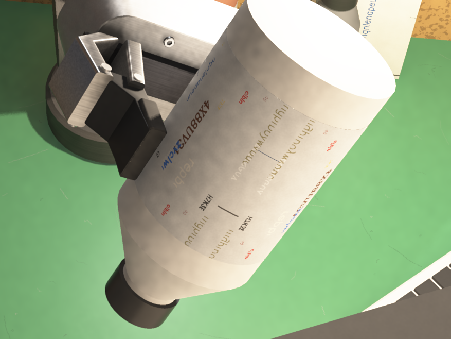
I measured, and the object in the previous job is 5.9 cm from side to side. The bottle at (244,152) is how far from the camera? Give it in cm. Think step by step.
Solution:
True size ≈ 6.3 cm
Edge pixels: (163, 123), (299, 214)
Apparent size = √((299 − 163)² + (214 − 123)²) = 164 px
Focal length ≈ 1140 px
Distance = focal length × true size / apparent size = 1140 × 6.3 / 164 = 43.8 cm
